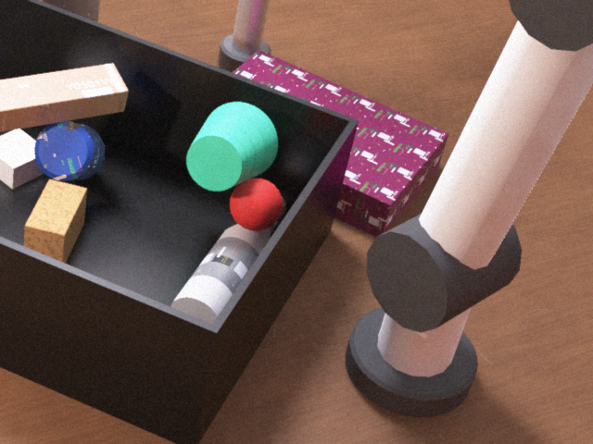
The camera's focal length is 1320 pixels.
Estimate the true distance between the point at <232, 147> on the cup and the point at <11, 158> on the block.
roughly 0.3m
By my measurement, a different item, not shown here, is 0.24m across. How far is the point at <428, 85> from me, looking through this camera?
roughly 1.92m
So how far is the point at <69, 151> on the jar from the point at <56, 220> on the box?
roughly 0.09m
